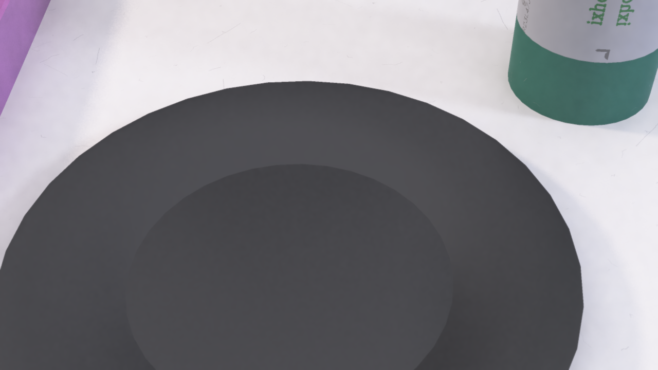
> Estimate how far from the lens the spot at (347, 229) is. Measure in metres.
0.408 m
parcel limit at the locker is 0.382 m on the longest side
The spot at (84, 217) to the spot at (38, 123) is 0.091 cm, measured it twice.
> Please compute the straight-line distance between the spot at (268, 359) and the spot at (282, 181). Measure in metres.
0.102 m
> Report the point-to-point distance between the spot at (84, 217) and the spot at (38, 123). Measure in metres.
It looks closer to 0.091 m, so I'd double-check that 0.091 cm.
